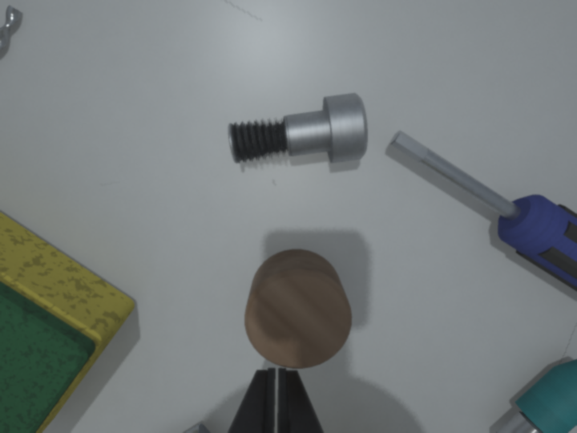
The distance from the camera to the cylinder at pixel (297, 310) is 9.9 cm.
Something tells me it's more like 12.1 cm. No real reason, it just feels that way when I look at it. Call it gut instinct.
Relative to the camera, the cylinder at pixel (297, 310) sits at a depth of 9.9 cm.
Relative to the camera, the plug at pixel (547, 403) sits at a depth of 11.7 cm.
